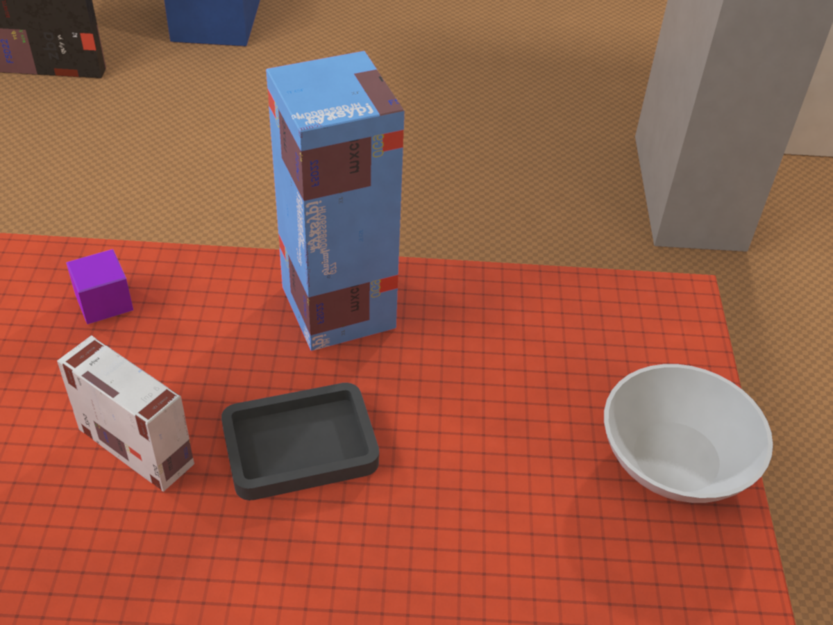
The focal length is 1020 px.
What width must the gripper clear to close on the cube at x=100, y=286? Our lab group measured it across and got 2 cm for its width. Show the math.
True span ≈ 2.0 cm (as stated)
Answer: 2.0 cm
